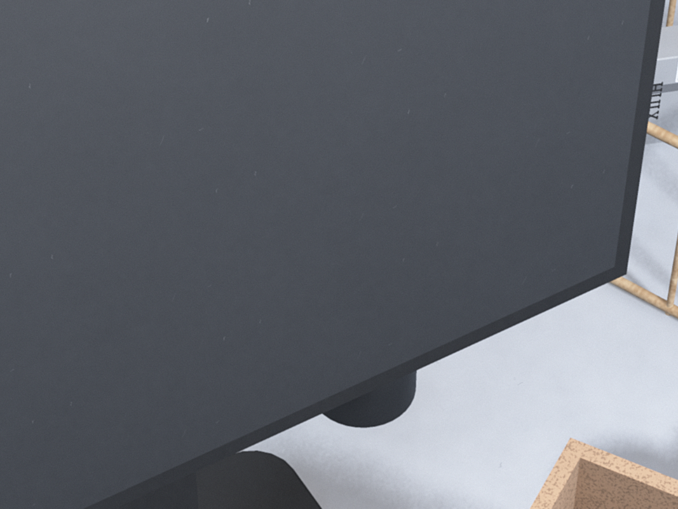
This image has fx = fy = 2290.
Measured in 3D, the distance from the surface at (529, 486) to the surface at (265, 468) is 14.2 cm.
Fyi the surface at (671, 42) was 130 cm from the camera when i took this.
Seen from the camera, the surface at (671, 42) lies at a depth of 130 cm.
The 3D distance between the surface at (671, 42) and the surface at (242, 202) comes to 46.5 cm.
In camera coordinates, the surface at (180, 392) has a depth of 96.8 cm.
